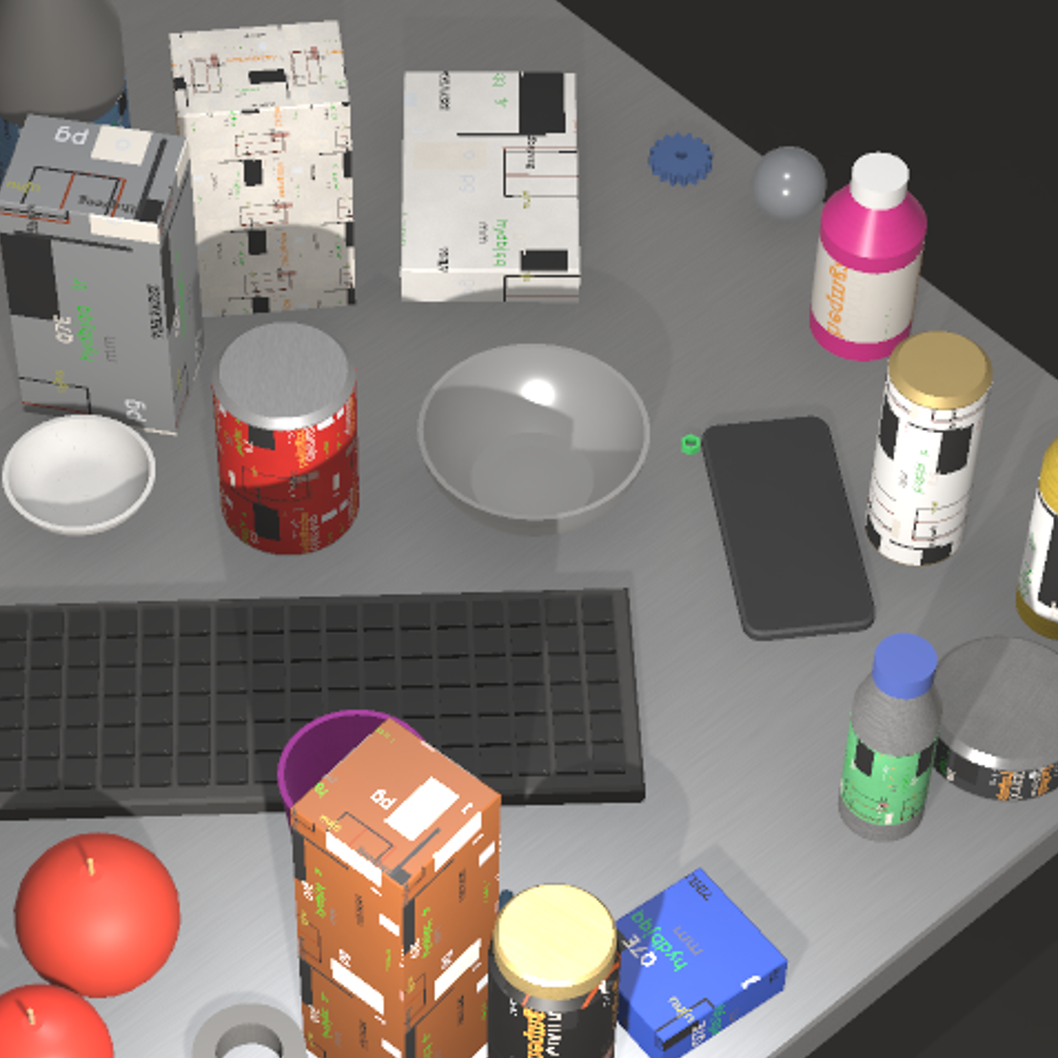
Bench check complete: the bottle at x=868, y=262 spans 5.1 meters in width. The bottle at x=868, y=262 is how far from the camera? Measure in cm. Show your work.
5.1 meters can't be right, so I'll go by the picture.
Actual size: about 5.5 cm
Opposite edges: (817, 250), (918, 263)
Size in the image = sqrt((918 - 817)^2 + (263 - 250)^2) = 102 px
Focal length: about 3640 px
Depth = focal length * actual size / size in the image = 3640 * 5.5 / 102 = 196.3 cm
